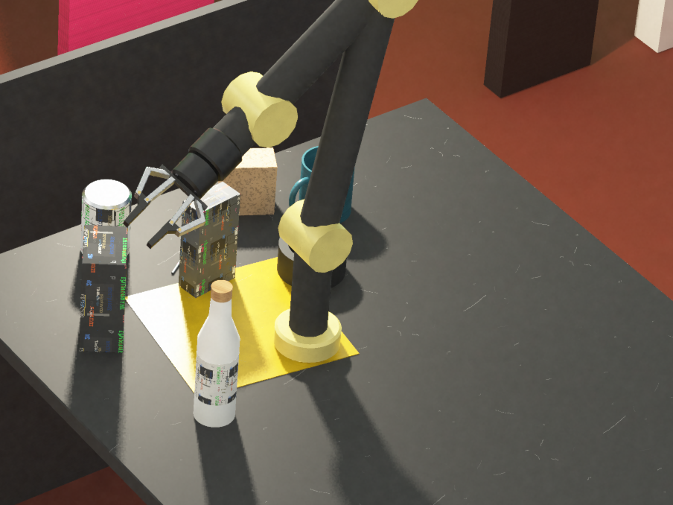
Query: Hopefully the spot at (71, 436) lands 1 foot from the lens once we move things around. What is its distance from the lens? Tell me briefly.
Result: Somewhere near 19.7 feet.
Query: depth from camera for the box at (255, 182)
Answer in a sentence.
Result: That's 17.7 feet.
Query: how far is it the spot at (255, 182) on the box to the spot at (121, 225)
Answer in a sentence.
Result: My estimate is 0.8 feet.
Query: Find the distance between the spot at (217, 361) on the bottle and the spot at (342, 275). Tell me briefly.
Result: Around 1.4 feet.
